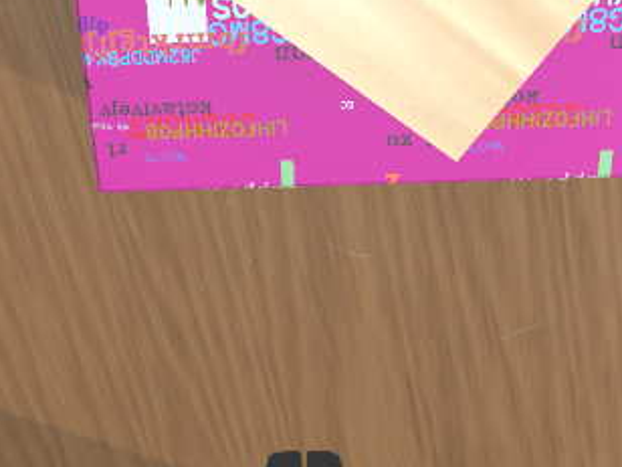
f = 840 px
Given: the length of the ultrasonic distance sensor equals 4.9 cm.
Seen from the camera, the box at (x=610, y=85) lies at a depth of 16.6 cm.
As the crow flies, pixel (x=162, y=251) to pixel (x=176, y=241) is 0.5 cm.
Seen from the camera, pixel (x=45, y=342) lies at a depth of 24.5 cm.
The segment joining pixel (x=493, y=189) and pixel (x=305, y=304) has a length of 6.2 cm.
